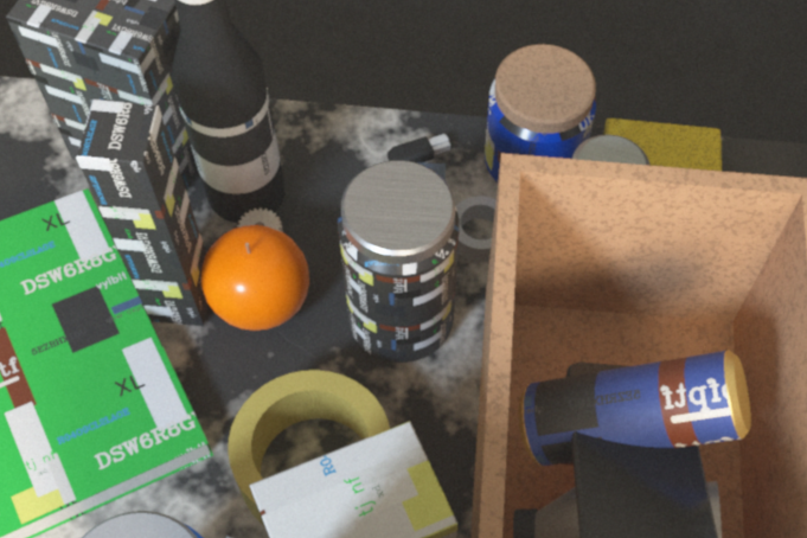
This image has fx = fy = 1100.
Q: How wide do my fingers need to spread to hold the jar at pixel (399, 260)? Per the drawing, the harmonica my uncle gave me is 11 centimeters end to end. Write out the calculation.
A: Depth ≈ 69.6 cm
Endpoints: (343, 261), (456, 261)
Apparent size = 456 - 343 = 113 px
True size = depth · apparent size / focal length = 69.6 · 113 / 1100 = 7.1 cm
